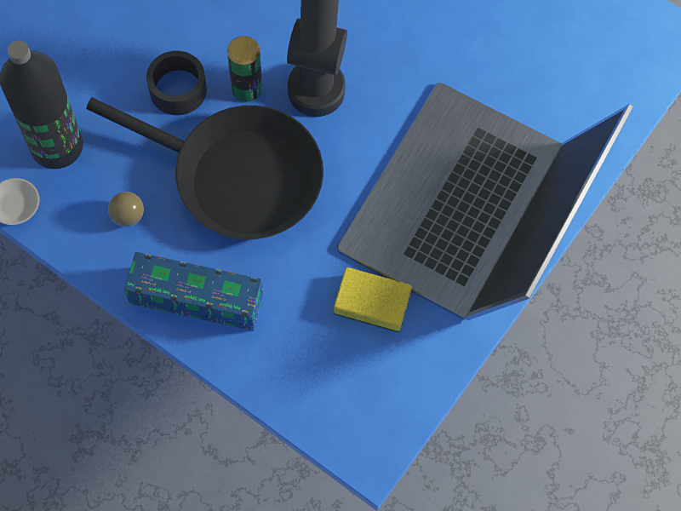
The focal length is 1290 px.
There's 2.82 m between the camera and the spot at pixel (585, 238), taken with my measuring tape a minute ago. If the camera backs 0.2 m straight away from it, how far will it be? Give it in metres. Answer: 3.02
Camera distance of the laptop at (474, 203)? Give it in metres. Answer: 2.12
